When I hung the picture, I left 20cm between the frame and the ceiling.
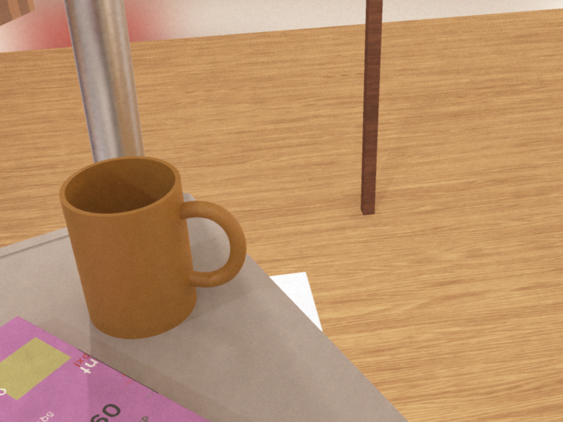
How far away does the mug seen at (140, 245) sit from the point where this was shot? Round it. about 39cm
